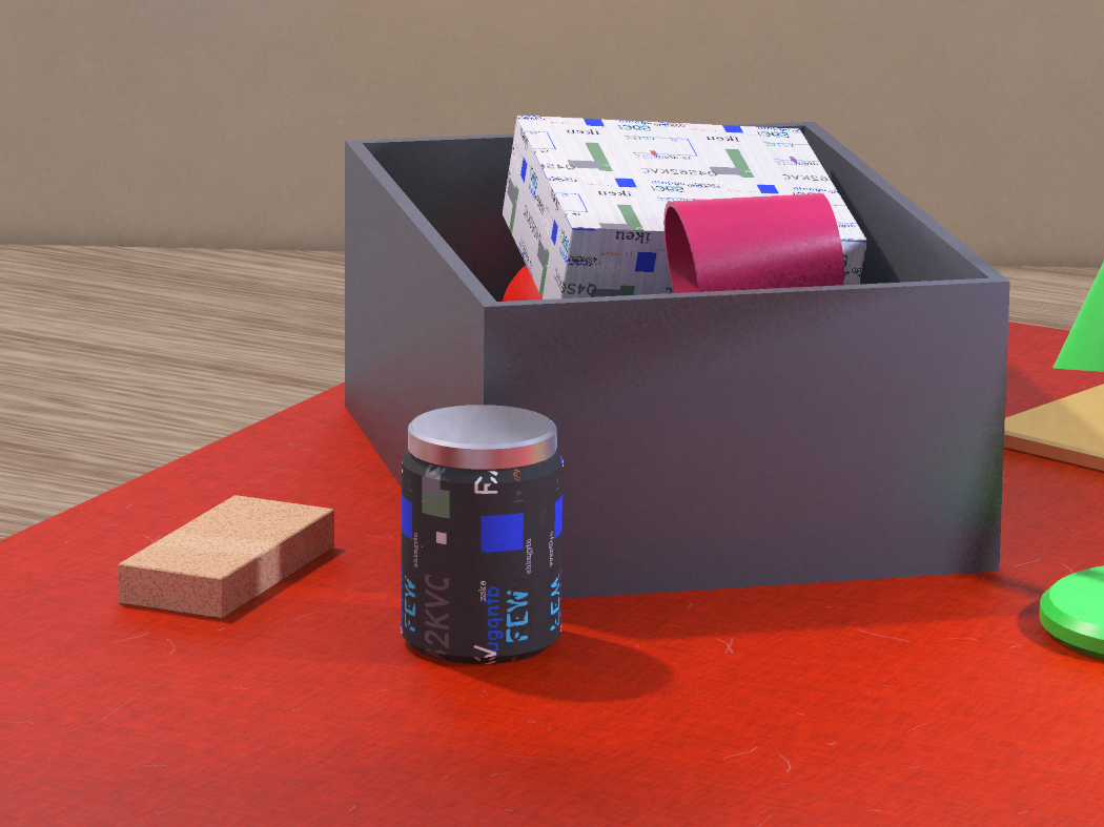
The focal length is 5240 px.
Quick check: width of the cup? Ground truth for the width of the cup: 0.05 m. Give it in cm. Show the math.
Real span = 5.0 cm (given)
No estimate is needed, so the answer is 5.0 cm.
